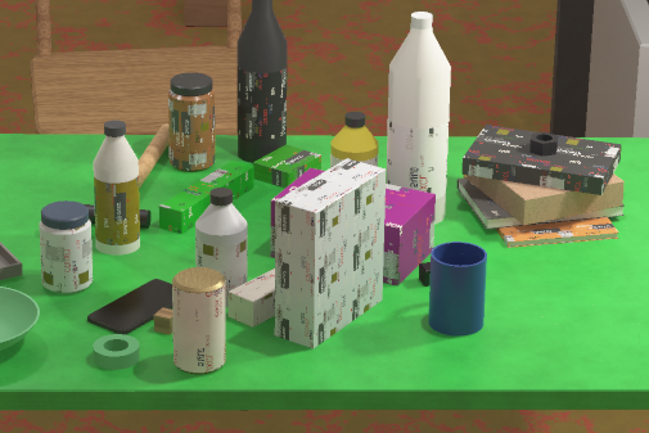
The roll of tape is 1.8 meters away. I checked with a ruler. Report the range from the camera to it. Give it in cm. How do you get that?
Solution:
Distance ≈ 180.0 cm (given)
No estimate is needed, so the answer is 180.0 cm.
